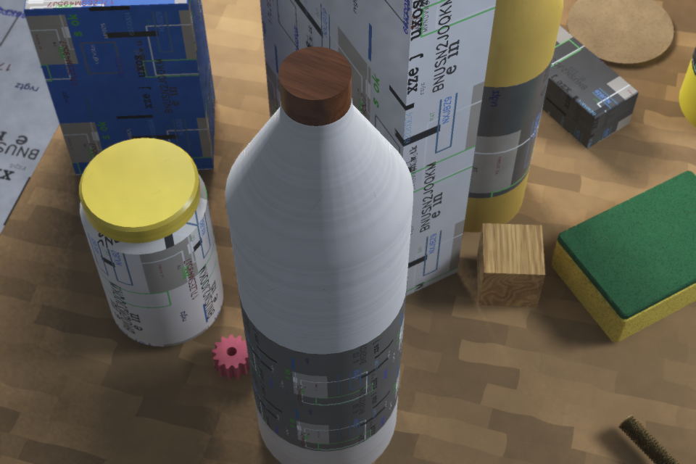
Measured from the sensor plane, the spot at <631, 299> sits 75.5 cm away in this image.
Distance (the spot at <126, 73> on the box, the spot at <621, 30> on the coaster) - 42.8 cm
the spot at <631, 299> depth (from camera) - 75.5 cm
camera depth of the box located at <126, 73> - 77.7 cm
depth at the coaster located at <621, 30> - 95.2 cm
